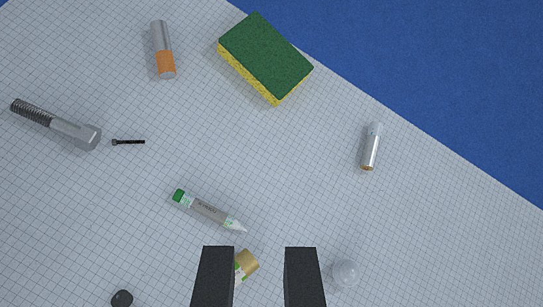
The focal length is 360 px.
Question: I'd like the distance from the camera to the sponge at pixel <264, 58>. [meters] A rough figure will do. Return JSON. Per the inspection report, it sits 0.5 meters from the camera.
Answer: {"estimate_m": 0.5}

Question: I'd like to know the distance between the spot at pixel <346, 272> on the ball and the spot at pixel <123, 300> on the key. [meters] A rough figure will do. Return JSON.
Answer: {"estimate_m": 0.26}

